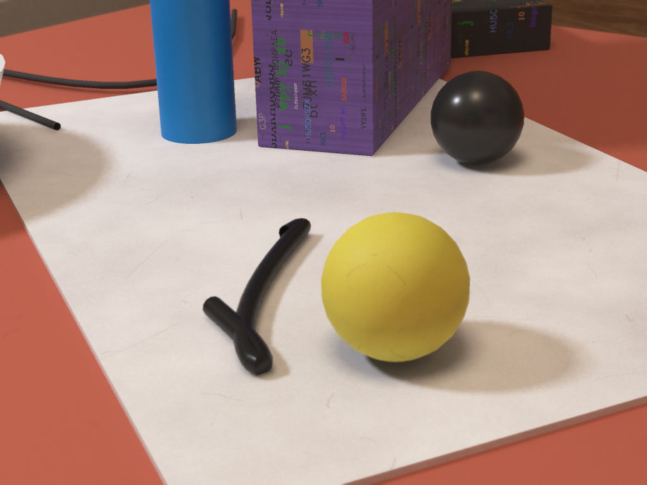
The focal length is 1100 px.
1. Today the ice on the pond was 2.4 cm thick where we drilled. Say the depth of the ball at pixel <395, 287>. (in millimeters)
Approx. 296 millimeters
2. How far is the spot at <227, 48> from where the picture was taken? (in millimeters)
Approx. 506 millimeters
